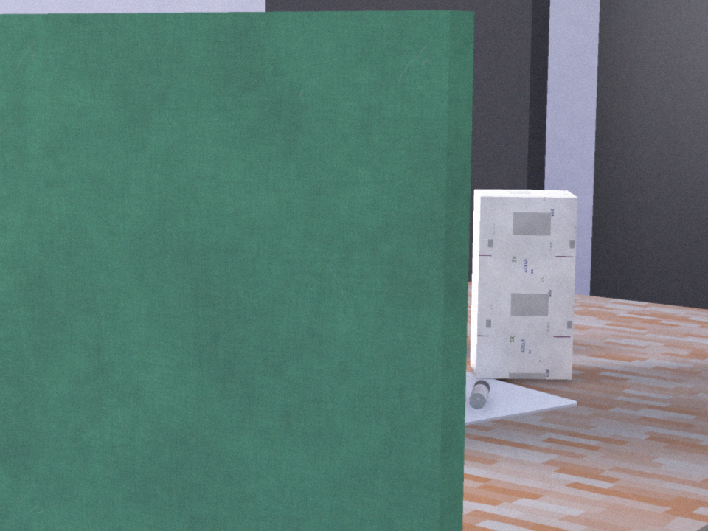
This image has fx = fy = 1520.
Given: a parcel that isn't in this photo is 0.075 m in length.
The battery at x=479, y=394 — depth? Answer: 1.267 m
